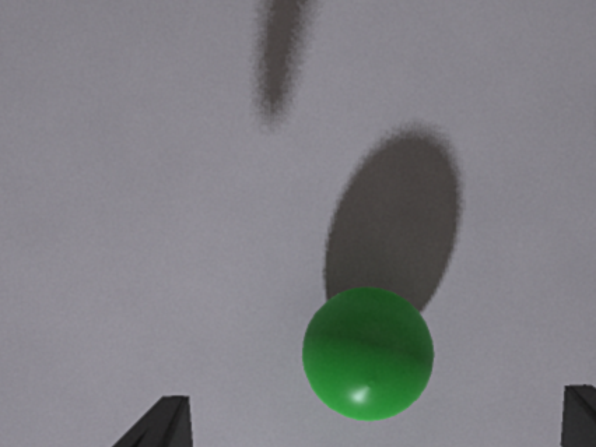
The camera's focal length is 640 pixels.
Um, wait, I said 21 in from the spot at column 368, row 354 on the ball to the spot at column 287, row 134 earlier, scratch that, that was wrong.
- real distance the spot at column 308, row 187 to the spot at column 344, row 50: 1.3 in
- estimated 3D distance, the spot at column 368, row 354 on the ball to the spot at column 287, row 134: 2.1 in
